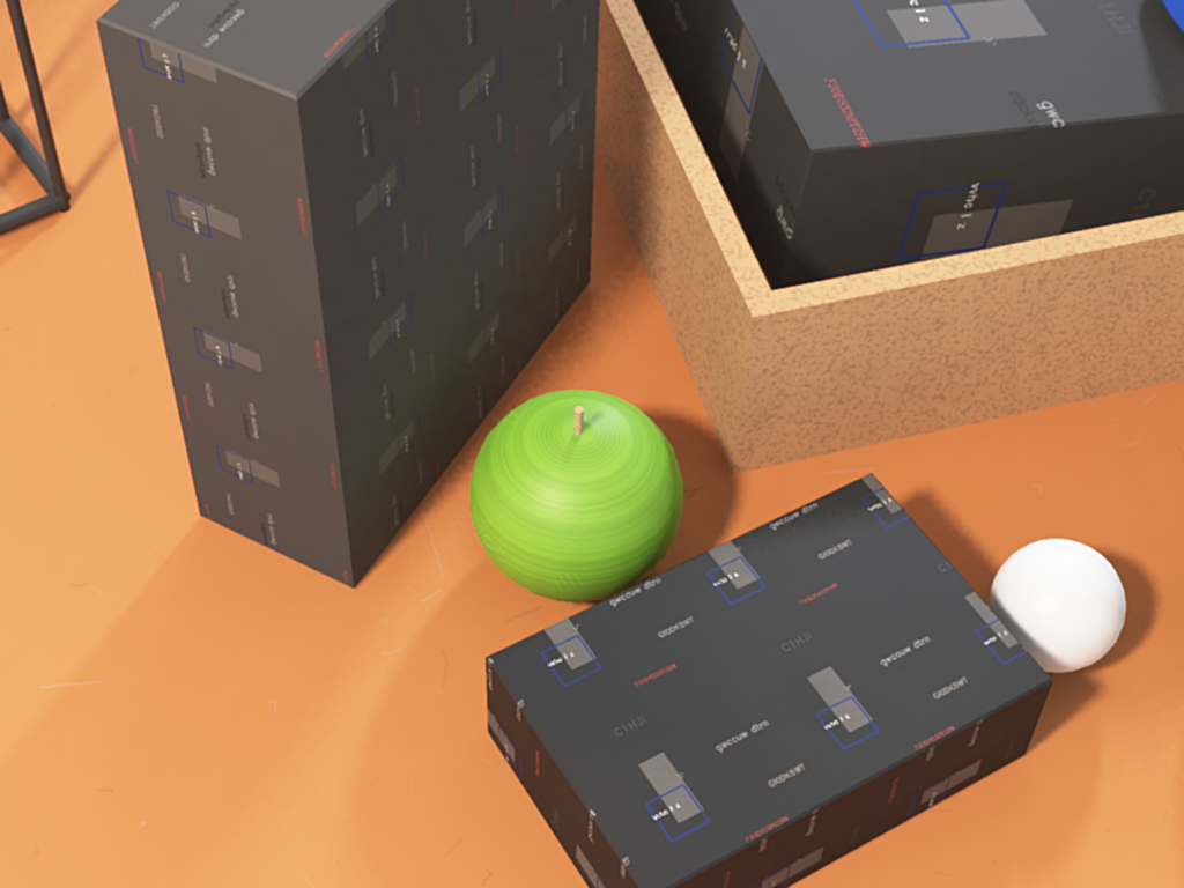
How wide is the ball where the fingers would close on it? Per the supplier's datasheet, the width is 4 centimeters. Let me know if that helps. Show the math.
True span ≈ 4.0 cm (your figure)
So the width is 4.0 cm.
